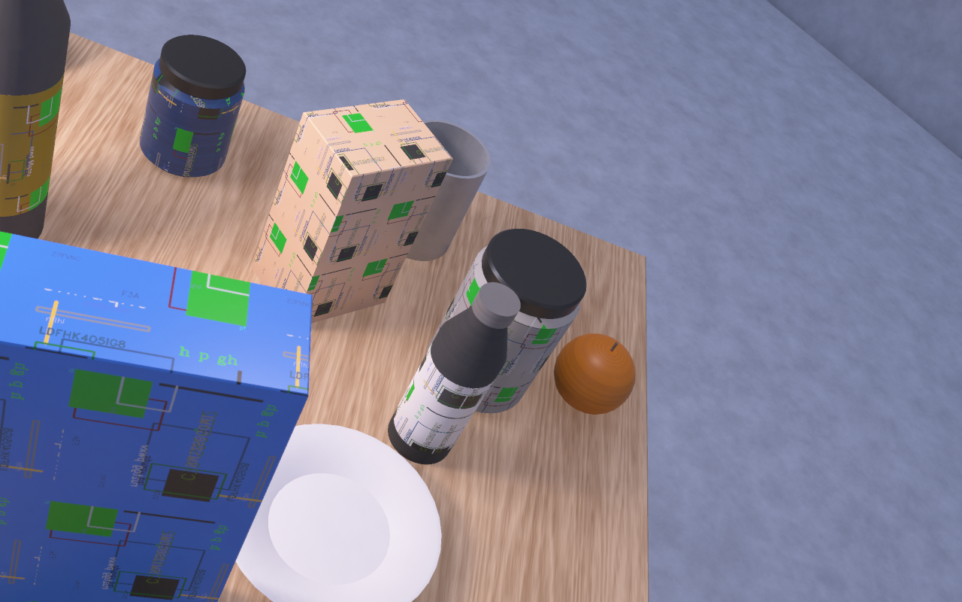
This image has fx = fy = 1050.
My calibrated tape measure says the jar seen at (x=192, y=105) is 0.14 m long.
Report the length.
0.14 m

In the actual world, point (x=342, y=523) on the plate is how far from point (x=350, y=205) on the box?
approximately 0.266 m

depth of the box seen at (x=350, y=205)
approximately 0.892 m

